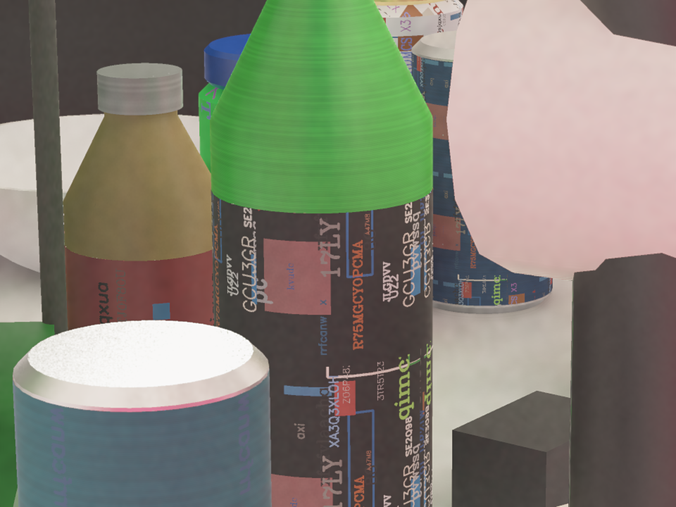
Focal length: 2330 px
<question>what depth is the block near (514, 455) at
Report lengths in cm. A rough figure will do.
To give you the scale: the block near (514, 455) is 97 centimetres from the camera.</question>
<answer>The block near (514, 455) is at a depth of 97 centimetres.</answer>
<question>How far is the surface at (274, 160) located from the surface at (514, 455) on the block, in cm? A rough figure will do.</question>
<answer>In the real scene, the surface at (514, 455) on the block and the surface at (274, 160) are separated by 19 centimetres, point to point.</answer>
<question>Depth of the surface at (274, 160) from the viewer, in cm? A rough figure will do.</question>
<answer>The surface at (274, 160) has a depth from the camera of 86 centimetres.</answer>
